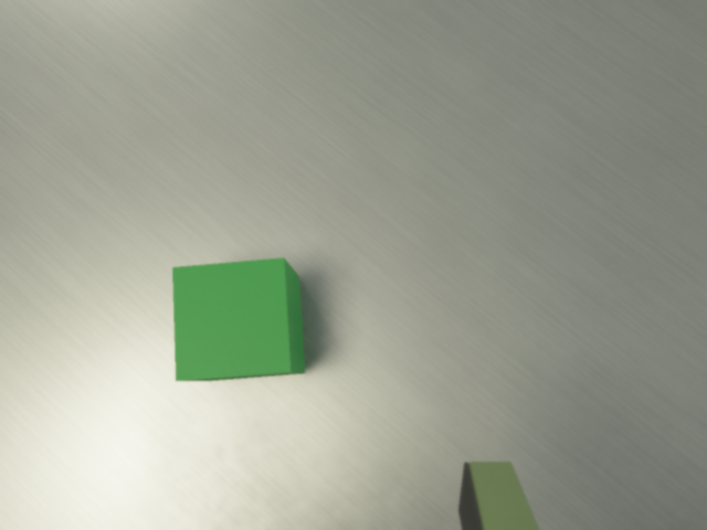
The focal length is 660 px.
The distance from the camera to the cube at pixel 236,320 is 16.4 centimeters.
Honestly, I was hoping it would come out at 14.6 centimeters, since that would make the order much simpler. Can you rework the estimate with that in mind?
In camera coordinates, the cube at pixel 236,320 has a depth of 16.4 centimeters.
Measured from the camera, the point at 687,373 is 18.4 centimeters away.
